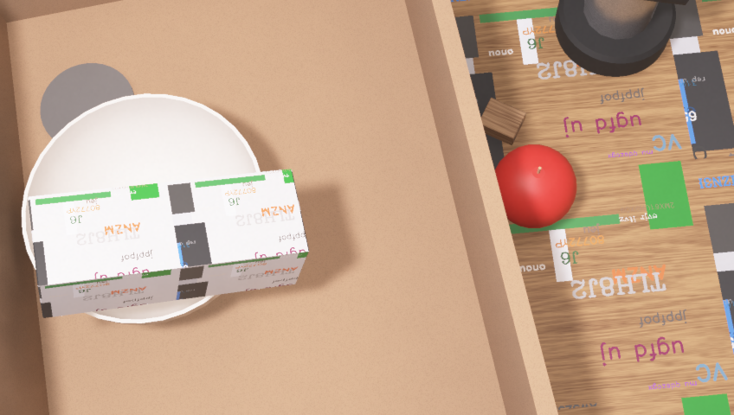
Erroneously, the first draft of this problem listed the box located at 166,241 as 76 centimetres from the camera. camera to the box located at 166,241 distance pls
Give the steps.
Physical size ≈ 9.2 cm
Opposite edges: (163, 182), (176, 299)
Apparent size = √((176 - 163)² + (299 - 182)²) = 118 px
Focal length ≈ 1120 px
Distance = focal length × physical size / apparent size = 1120 × 9.2 / 118 = 87.3 cm
